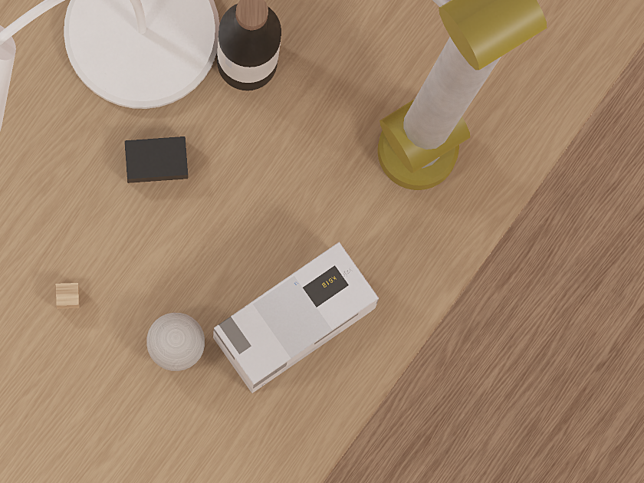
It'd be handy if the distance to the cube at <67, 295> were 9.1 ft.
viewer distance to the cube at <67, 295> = 12.5 ft
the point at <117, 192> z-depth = 12.6 ft
